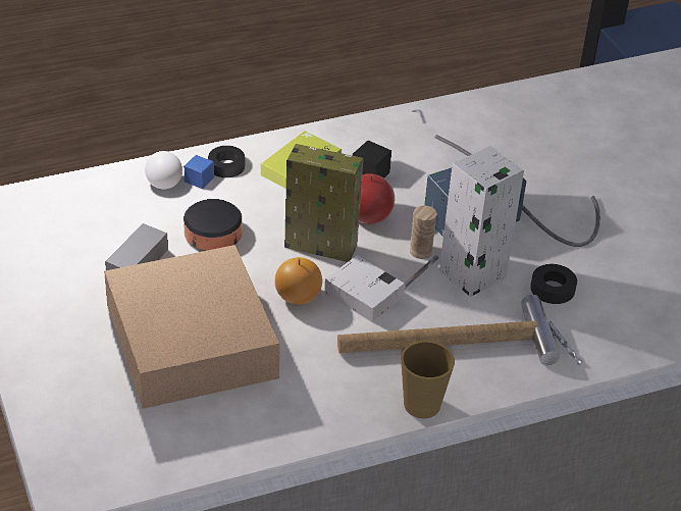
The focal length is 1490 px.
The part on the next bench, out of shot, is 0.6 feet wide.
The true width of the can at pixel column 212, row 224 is 0.3 feet.
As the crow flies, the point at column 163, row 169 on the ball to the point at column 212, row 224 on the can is 0.4 feet.
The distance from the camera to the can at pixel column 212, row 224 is 7 feet.
